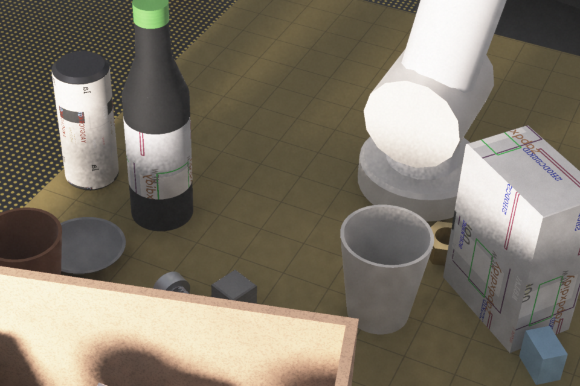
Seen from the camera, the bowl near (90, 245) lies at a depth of 100.2 centimeters.
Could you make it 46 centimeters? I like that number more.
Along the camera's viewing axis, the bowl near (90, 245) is 100.2 centimeters out.
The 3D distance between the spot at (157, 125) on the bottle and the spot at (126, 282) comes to 14.6 centimeters.
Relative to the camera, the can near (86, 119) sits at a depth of 100.9 centimeters.
